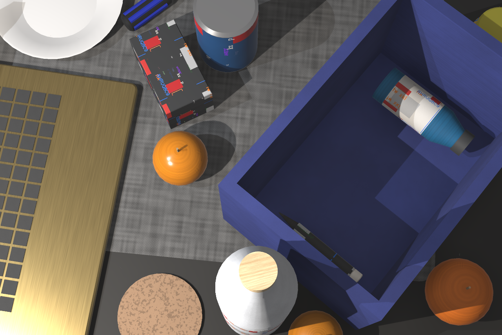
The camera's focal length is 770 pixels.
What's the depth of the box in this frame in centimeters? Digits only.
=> 89.3
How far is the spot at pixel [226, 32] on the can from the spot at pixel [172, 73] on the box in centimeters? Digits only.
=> 8.8
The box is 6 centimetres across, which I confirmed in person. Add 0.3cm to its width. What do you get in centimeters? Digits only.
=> 6.3
